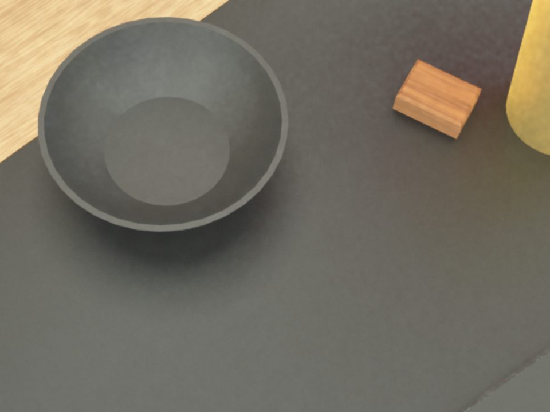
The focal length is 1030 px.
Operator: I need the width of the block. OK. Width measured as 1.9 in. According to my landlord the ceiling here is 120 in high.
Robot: 1.9 in.
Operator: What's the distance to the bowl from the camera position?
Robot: 27 in.
